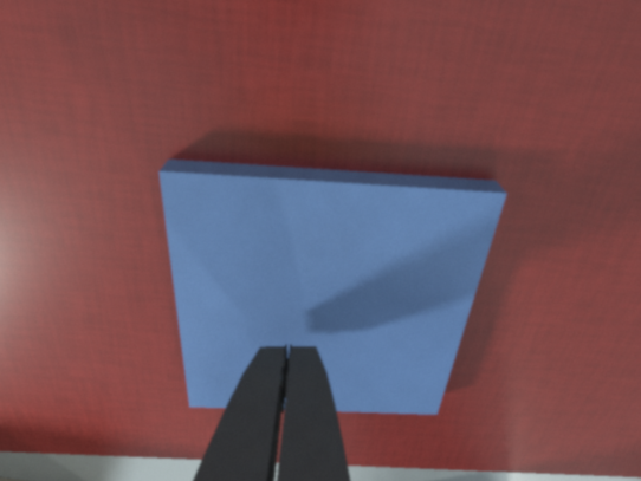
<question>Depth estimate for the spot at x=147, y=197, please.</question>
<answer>about 12 cm</answer>
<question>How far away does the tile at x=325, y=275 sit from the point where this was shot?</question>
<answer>about 12.4 cm</answer>
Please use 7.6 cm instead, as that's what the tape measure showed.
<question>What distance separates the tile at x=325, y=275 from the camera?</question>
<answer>7.6 cm</answer>
